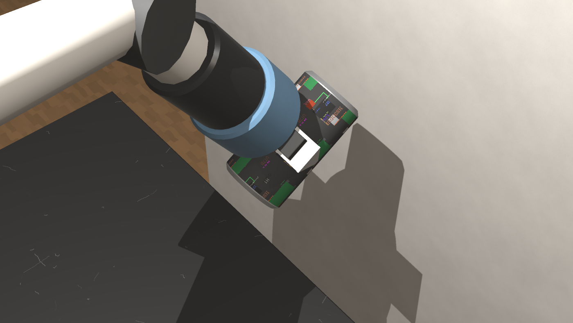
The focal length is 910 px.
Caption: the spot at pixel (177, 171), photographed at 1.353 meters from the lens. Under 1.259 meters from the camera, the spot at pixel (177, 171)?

No

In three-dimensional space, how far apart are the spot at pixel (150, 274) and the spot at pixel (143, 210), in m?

Roughly 0.115 meters

